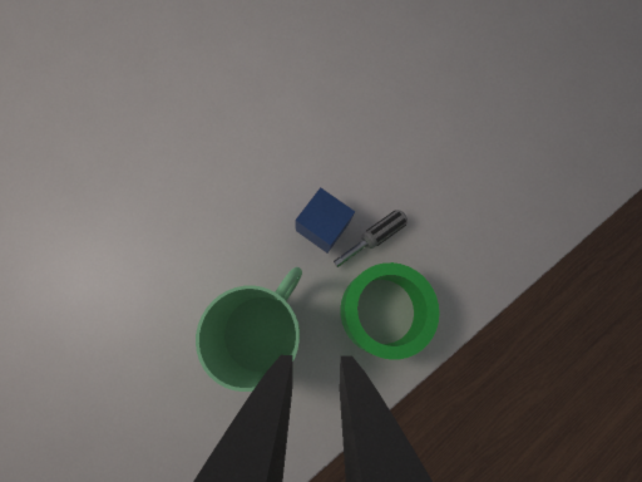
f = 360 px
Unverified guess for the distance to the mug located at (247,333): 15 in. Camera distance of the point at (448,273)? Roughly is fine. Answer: 18 in
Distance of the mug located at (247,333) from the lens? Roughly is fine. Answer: 17 in
